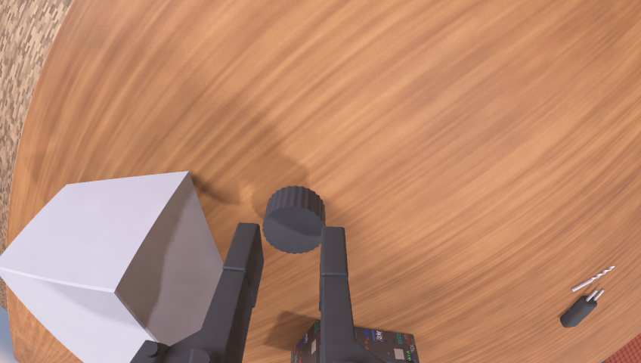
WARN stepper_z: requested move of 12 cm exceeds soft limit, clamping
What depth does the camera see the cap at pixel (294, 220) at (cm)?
13.1
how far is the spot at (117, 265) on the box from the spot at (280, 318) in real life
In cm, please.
14.4
